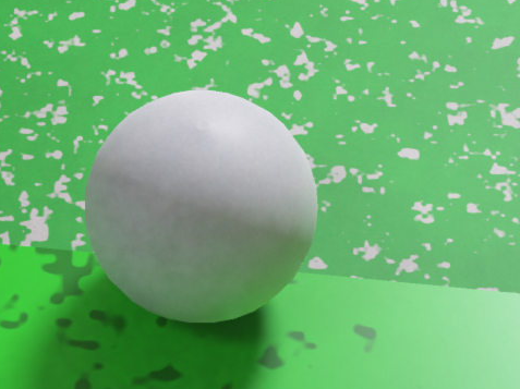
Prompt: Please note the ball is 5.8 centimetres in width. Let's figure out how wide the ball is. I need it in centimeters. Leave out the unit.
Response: 5.8

